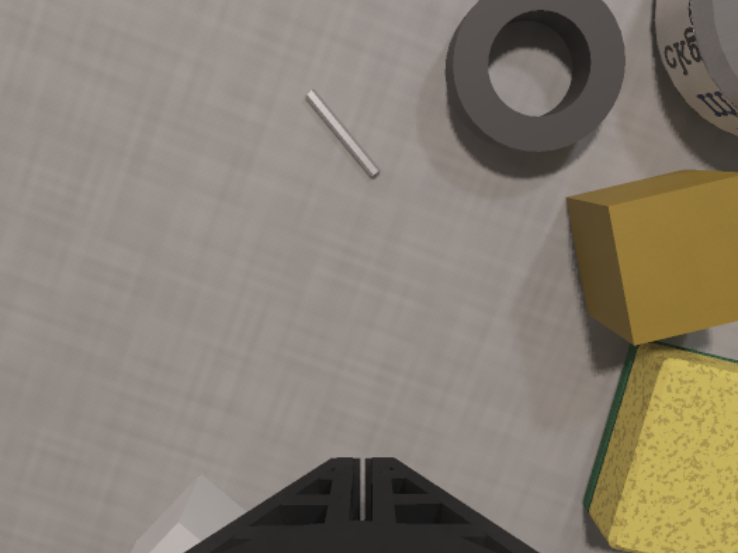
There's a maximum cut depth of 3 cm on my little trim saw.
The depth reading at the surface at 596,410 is 26 cm.
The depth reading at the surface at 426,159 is 25 cm.
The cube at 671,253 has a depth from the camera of 21 cm.
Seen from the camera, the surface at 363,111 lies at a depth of 24 cm.
